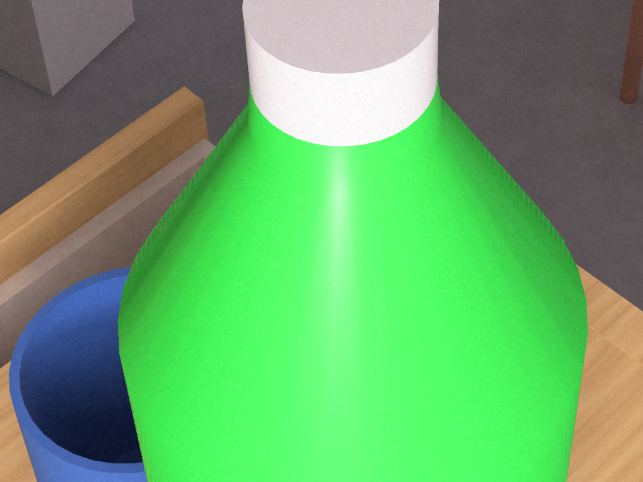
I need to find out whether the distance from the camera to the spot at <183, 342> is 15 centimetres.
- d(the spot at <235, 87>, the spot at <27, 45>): 32.4 centimetres.
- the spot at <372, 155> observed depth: 26.8 centimetres.
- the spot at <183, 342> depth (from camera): 30 centimetres.
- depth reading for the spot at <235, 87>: 268.6 centimetres.
